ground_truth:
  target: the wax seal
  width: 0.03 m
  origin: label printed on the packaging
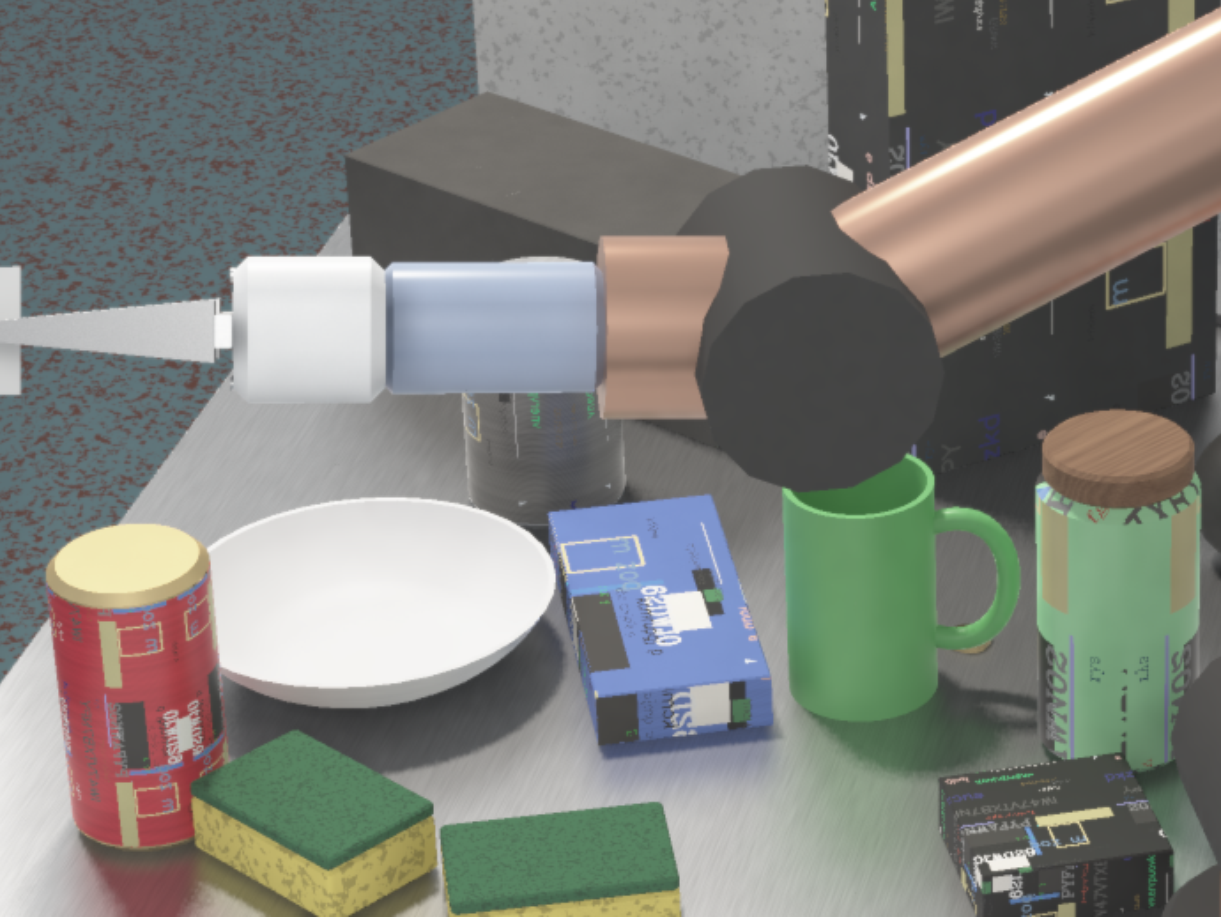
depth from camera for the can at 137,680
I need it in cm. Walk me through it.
Real span ≈ 6.5 cm
Endpoints: (59, 695), (221, 679)
Span in the image = sqrt((221 - 59)^2 + (695 - 679)^2) = 163 px
Focal length ≈ 4420 px
Distance from the camera = focal length * real span / span in the image = 4420 * 6.5 / 163 = 176.3 cm
